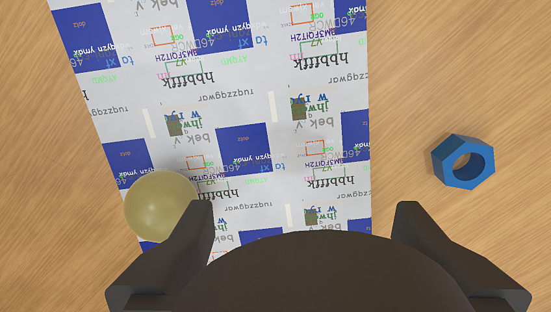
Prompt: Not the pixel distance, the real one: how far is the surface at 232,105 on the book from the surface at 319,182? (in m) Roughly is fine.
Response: 0.07

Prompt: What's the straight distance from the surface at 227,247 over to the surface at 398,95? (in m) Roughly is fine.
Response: 0.16

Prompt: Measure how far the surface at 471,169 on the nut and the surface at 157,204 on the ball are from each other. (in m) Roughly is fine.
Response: 0.2

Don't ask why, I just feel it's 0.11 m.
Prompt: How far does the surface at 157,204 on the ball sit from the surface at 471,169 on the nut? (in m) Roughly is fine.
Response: 0.2

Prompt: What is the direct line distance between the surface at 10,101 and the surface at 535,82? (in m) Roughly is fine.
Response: 0.35

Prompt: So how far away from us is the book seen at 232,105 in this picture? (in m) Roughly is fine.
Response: 0.18

